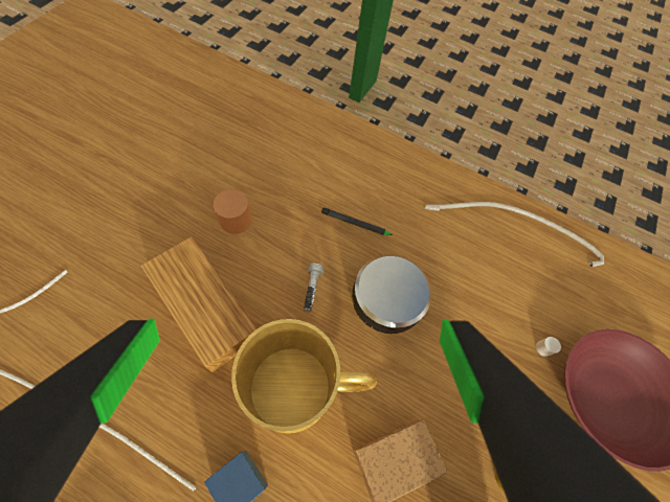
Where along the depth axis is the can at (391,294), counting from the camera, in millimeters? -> Approx. 407 mm
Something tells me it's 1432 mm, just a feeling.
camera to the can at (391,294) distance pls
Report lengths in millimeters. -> Approx. 407 mm
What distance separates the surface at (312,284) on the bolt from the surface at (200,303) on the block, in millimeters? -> Approx. 120 mm
